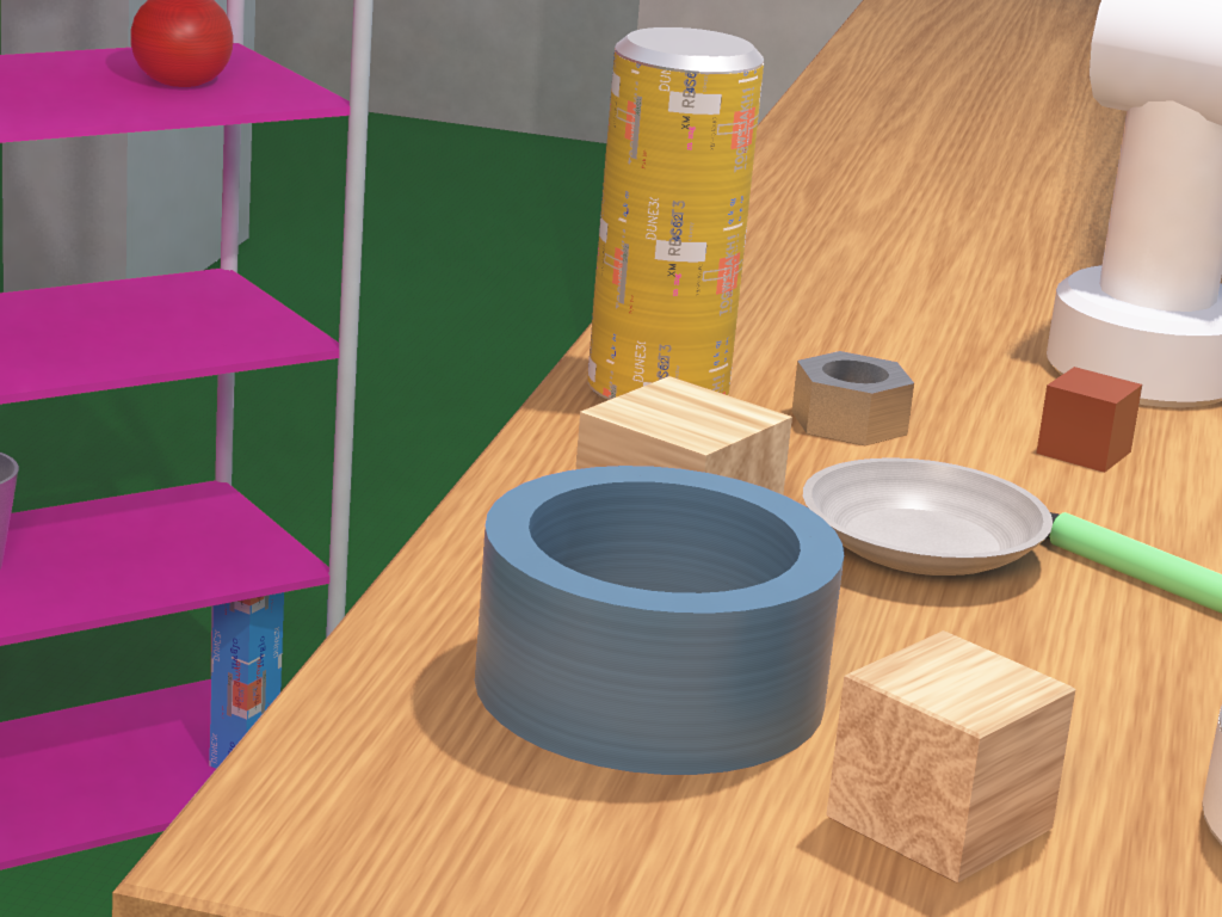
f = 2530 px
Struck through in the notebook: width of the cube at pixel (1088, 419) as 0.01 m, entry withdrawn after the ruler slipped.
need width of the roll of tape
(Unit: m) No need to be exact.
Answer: 0.1 m
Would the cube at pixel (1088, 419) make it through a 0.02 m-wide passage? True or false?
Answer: false
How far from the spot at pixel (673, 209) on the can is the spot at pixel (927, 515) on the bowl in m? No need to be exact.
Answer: 0.14 m
